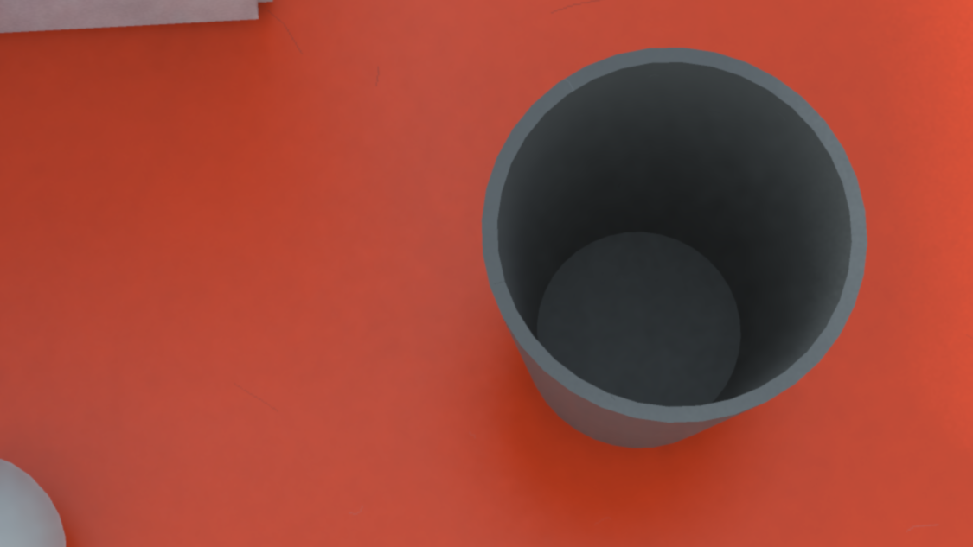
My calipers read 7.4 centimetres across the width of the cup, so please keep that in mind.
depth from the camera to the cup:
61.8 centimetres
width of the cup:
7.4 centimetres
